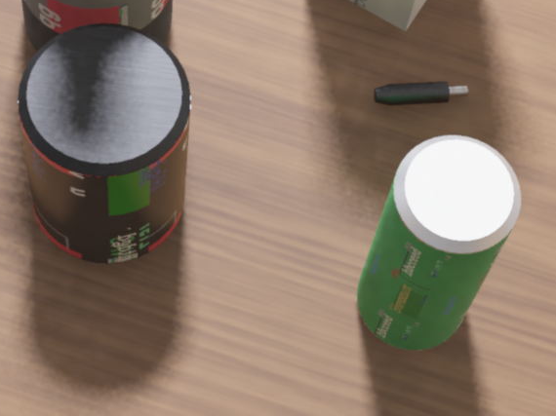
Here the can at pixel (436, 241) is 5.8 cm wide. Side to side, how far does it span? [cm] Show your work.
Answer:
Physical span = 5.8 cm (as stated)
No estimate is needed, so the answer is 5.8 cm.
